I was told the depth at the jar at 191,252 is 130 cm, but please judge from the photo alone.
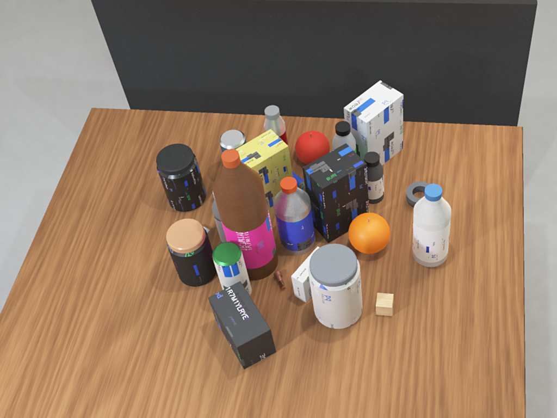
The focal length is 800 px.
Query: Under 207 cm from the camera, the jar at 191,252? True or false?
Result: True.
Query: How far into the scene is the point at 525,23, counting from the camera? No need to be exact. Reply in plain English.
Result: I'd say 173 cm.
